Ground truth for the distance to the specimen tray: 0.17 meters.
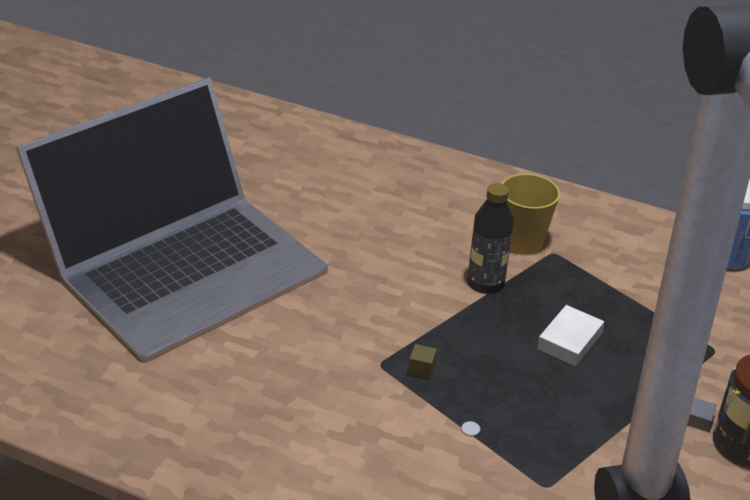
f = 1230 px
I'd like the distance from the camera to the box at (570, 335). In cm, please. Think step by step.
Actual size ≈ 6.6 cm
Endpoints: (548, 325), (592, 345)
Size in the image = √((592 − 548)² + (345 − 325)²) = 48 px
Depth = focal length × actual size ÷ size in the image = 1230 × 6.6 ÷ 48 = 169.1 cm
